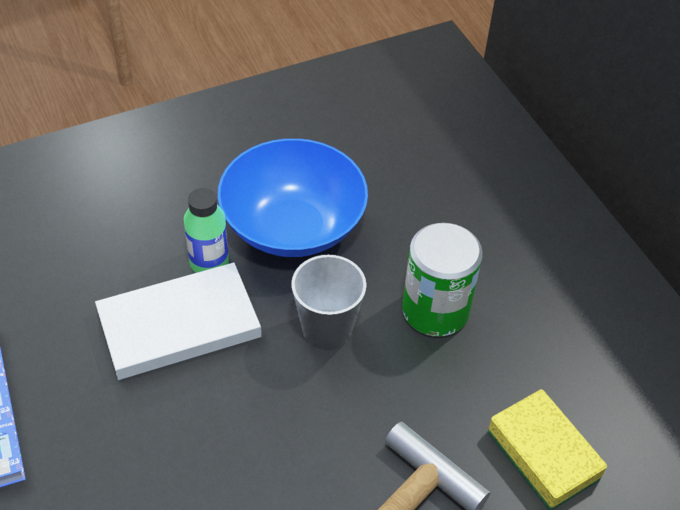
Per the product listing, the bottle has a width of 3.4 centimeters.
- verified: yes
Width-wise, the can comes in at 5.7 centimeters.
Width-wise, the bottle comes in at 3.4 centimeters.
